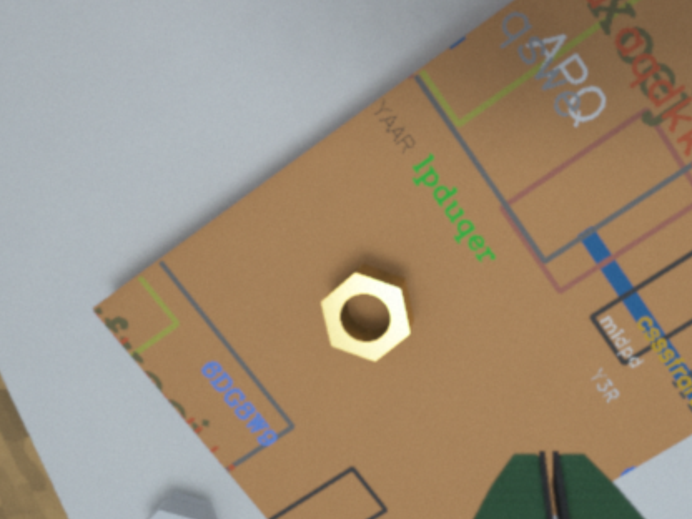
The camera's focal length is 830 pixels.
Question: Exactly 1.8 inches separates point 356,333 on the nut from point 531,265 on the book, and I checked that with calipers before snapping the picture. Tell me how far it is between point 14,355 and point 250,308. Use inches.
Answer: 2.9 inches

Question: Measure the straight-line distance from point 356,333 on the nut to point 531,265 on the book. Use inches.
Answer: 1.8 inches

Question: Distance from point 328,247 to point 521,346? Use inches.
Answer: 2.1 inches

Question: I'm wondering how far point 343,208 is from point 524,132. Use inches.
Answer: 1.9 inches

